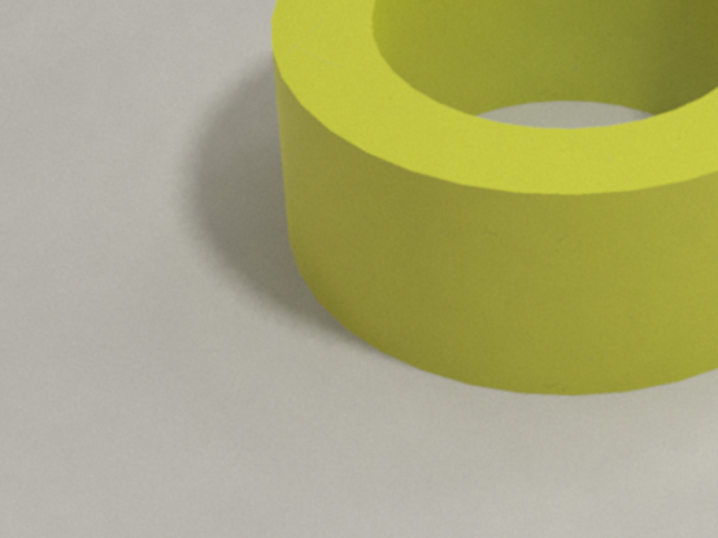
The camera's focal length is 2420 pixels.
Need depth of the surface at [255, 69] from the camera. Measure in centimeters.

54.5

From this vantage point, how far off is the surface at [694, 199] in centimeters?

43

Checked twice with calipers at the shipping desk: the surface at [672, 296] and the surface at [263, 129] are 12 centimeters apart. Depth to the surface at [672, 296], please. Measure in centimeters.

44.2

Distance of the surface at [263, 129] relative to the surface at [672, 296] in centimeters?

12

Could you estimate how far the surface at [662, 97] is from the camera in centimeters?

51.8

